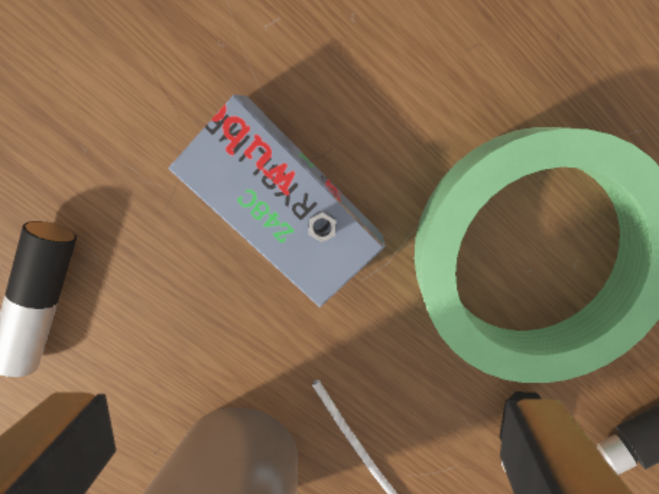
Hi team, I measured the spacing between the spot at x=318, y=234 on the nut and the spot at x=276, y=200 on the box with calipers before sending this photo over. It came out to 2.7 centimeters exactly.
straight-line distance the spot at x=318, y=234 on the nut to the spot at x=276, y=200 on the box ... 2.7 centimeters.
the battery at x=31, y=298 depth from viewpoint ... 27.8 centimeters.
